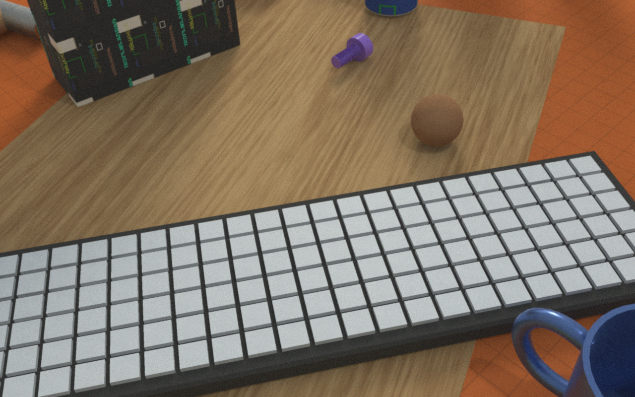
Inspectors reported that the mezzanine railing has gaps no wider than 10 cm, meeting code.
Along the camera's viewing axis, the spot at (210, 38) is 63.5 cm out.
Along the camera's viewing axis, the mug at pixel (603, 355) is 34.8 cm out.
